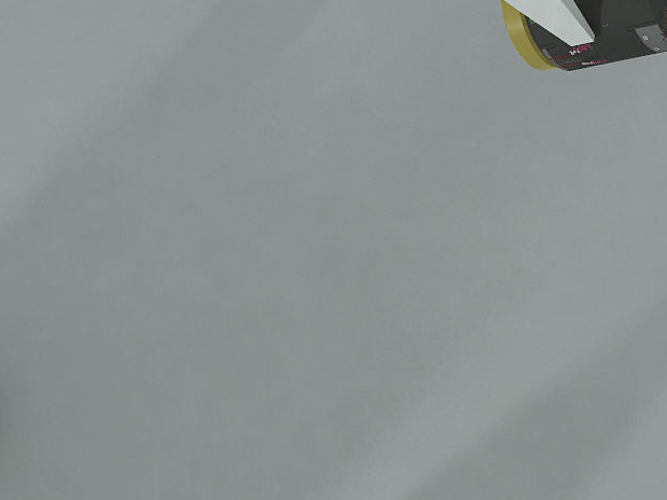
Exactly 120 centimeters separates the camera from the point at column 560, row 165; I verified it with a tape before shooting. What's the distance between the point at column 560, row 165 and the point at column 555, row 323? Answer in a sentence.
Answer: I get 19.3 centimeters.
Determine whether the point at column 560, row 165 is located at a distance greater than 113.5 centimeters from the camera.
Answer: yep
